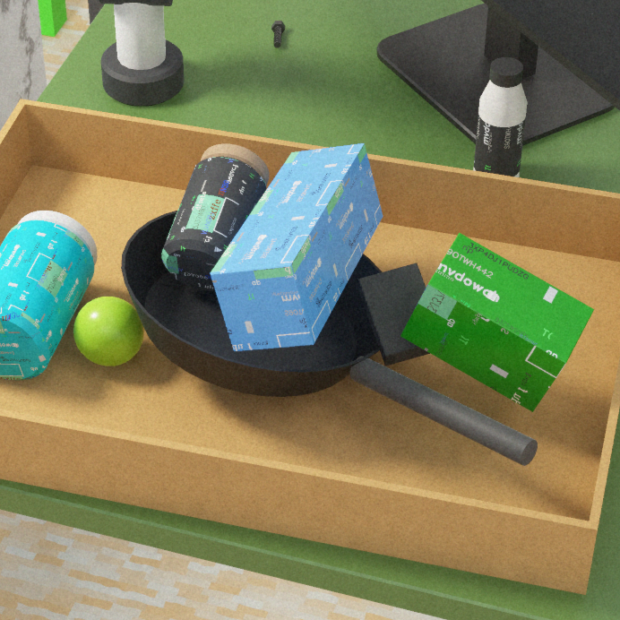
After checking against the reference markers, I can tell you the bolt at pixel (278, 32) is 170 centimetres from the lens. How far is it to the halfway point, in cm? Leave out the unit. 85
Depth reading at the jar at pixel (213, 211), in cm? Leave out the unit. 136
